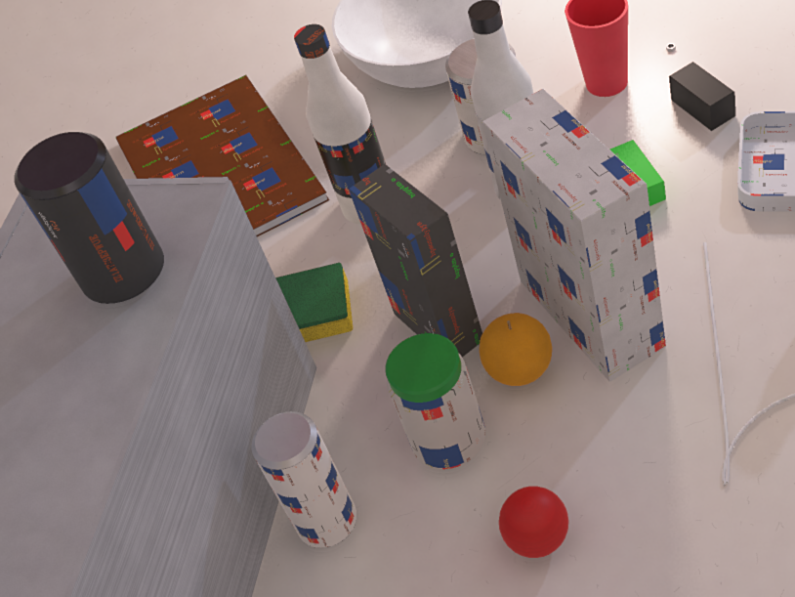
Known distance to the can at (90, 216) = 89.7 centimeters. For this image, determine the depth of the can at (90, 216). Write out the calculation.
Distance = 89.7 cm, as given
There's nothing to calculate: the depth is 89.7 cm.
